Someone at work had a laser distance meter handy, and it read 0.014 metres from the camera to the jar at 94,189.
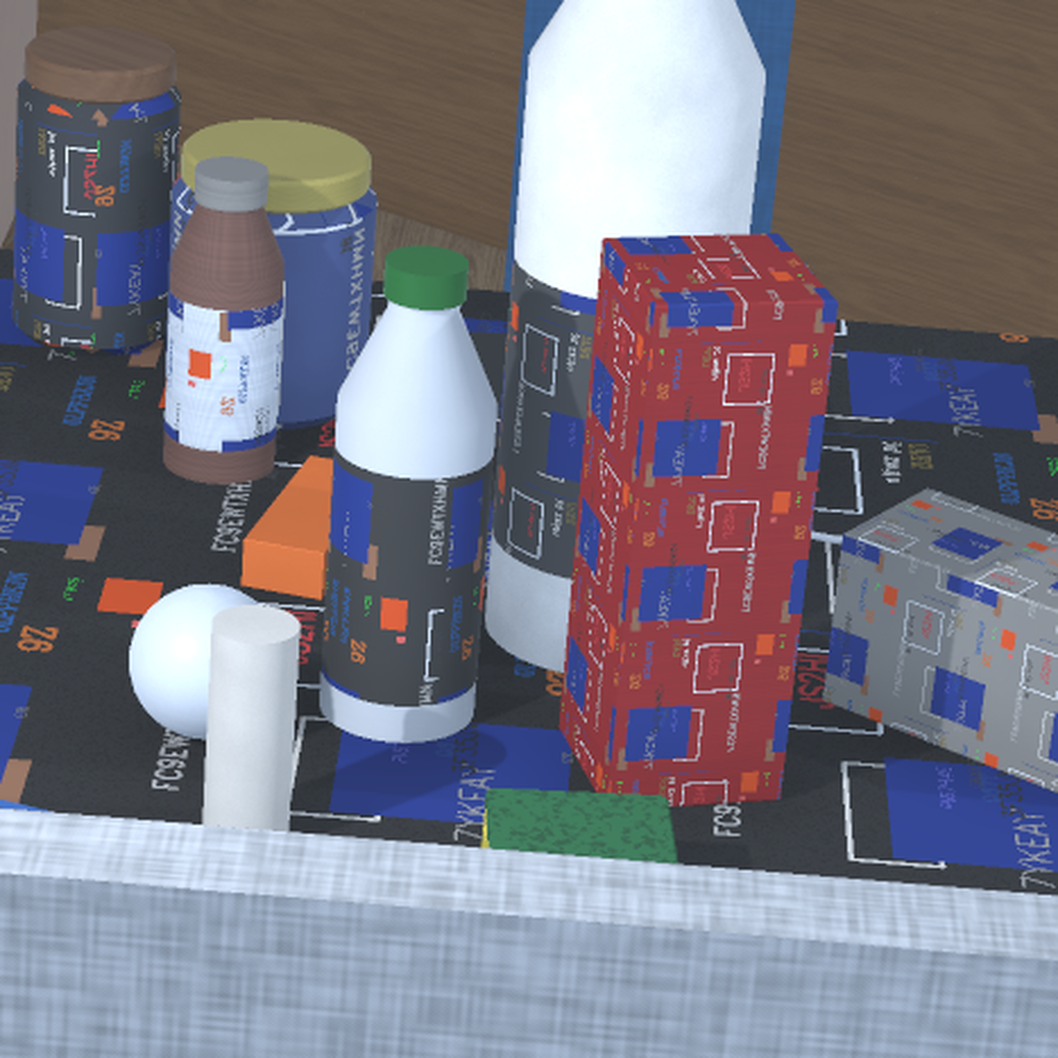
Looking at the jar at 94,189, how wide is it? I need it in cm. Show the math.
0.014 metres can't be right, so I'll go by the picture.
Depth ≈ 176.6 cm
Edge pixels: (17, 189), (171, 192)
Size in the image = sqrt((171 - 17)^2 + (192 - 189)^2) = 154 px
Focal length ≈ 4020 px
True size = depth * size in the image / focal length = 176.6 * 154 / 4020 = 6.8 cm
